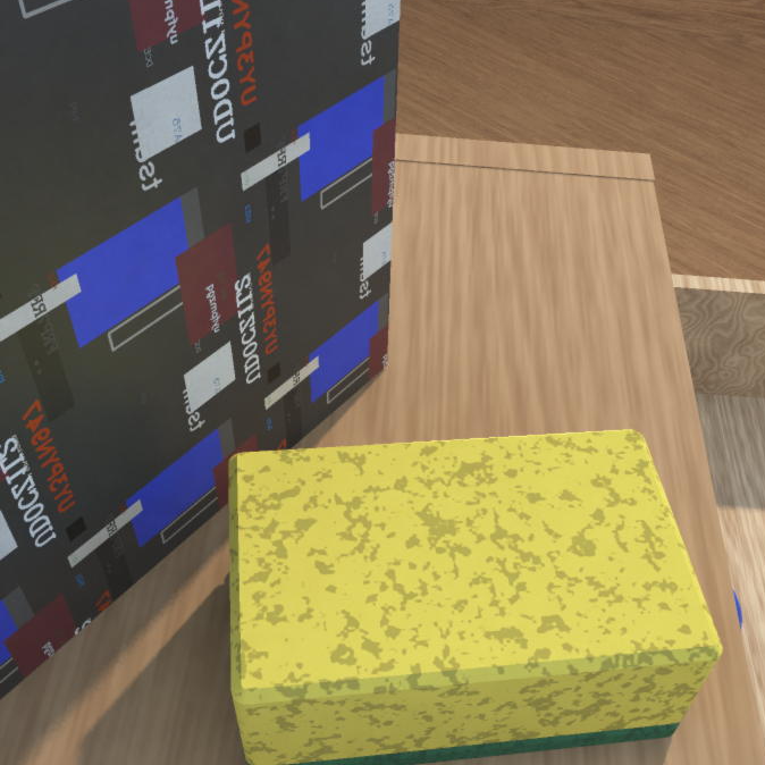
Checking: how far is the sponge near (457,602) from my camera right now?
around 18.5cm
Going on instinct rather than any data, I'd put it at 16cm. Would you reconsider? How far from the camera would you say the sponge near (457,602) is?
around 18.5cm
